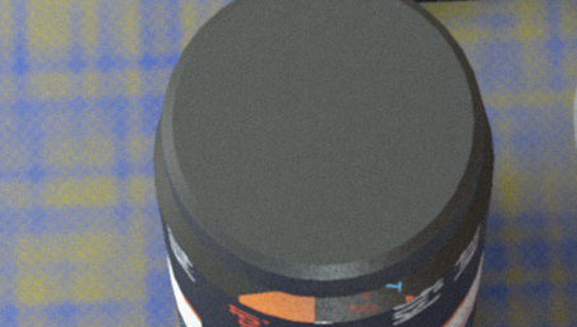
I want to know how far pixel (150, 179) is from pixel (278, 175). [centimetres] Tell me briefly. Roughly 12.1 cm.
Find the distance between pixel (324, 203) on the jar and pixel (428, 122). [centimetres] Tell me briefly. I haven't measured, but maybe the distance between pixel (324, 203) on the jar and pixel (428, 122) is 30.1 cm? approx 2.3 cm
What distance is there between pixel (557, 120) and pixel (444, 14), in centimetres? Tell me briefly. Looks like 3.3 cm.
